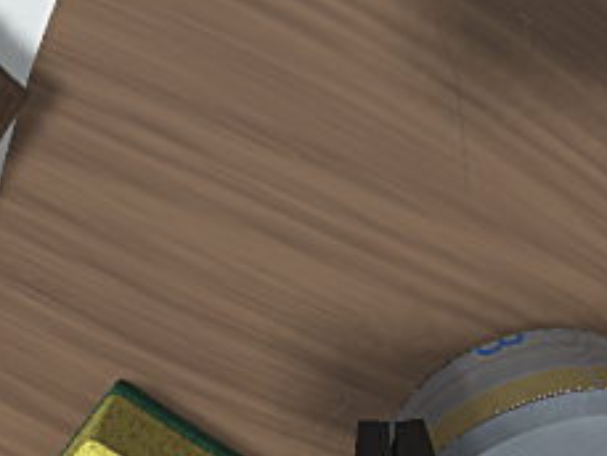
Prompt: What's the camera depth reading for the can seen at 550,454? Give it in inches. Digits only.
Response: 4.2

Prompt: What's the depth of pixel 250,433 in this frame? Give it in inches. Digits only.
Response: 6

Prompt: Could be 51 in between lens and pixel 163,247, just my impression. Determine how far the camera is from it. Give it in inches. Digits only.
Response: 5.2

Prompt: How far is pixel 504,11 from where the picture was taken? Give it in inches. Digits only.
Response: 4.2

